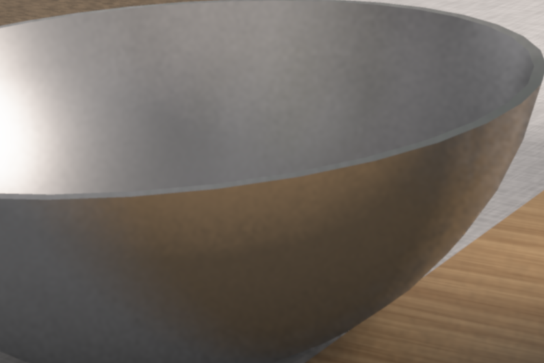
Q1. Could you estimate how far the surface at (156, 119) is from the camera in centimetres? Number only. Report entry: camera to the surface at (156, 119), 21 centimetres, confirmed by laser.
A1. 21

